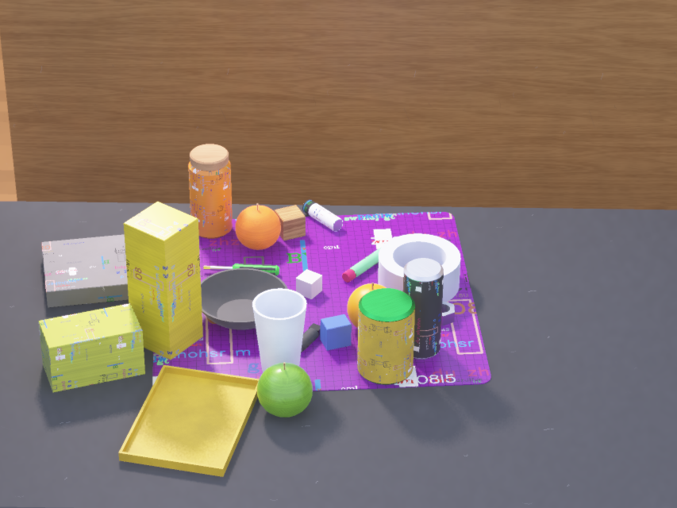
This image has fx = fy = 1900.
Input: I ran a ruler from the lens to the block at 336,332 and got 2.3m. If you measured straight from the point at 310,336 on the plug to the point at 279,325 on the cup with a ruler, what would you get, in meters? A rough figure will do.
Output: about 0.1m
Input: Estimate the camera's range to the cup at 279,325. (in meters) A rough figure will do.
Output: about 2.2m
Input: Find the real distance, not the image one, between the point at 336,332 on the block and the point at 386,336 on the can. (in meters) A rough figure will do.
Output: about 0.1m
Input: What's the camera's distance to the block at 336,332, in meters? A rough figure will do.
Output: 2.3m
